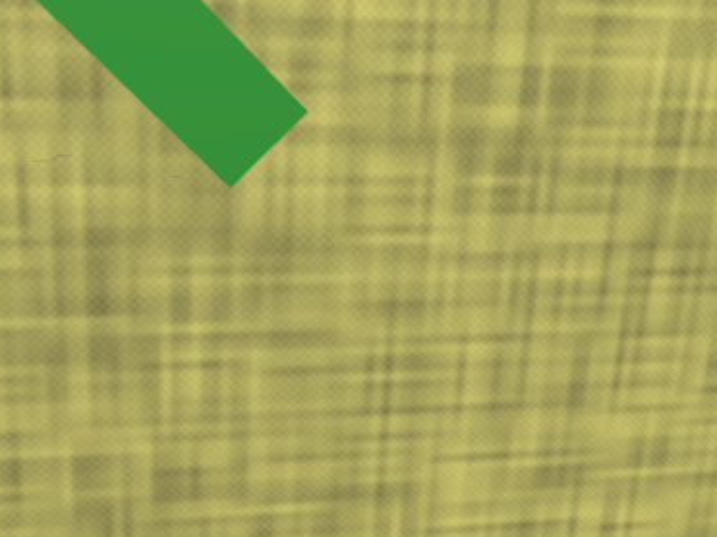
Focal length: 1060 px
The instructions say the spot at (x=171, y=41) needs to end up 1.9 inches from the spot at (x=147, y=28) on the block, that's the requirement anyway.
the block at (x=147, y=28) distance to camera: 9.5 inches
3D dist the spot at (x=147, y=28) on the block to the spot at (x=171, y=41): 0.2 inches
